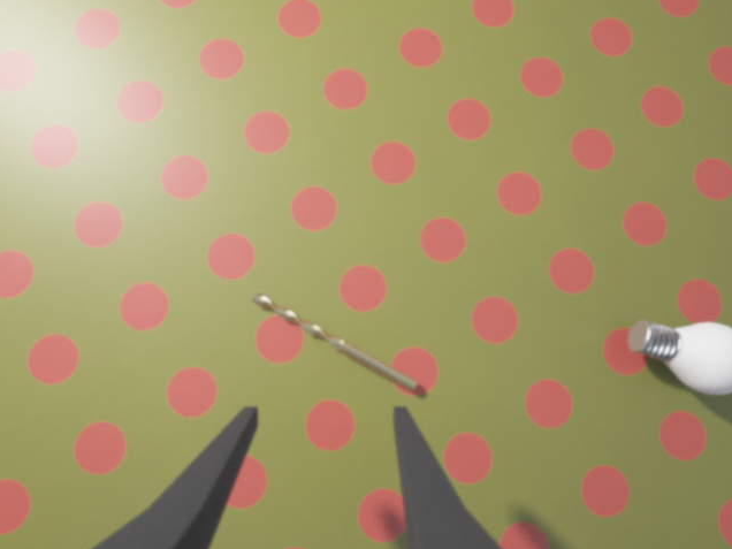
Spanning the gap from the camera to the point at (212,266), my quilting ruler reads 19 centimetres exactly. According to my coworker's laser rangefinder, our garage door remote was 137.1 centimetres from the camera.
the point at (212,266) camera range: 19 centimetres
